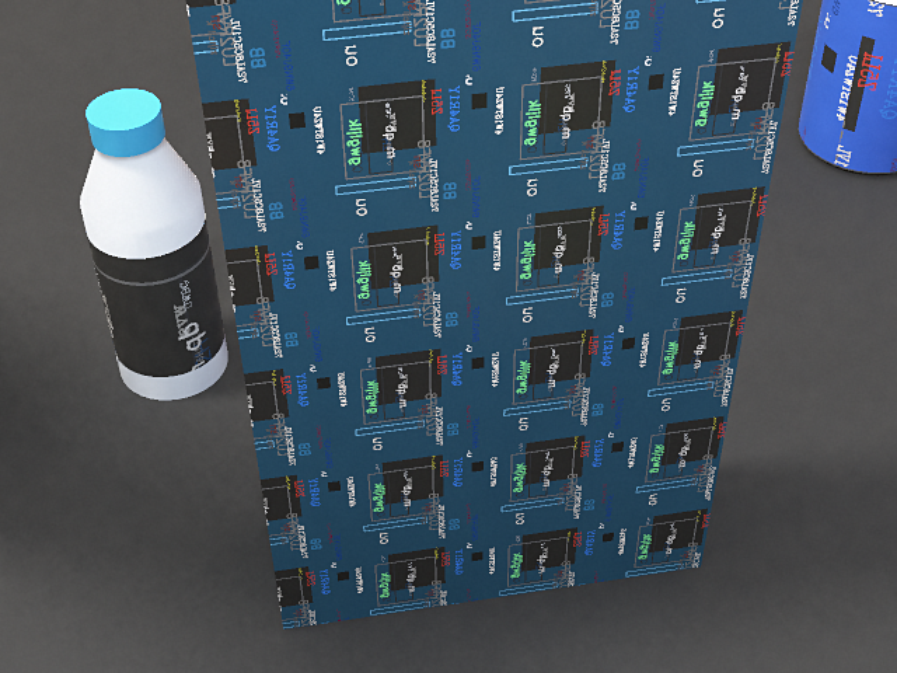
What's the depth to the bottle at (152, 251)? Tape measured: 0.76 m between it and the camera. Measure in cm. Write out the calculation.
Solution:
Depth ~ 76.0 cm, as given
So the depth is 76.0 cm.
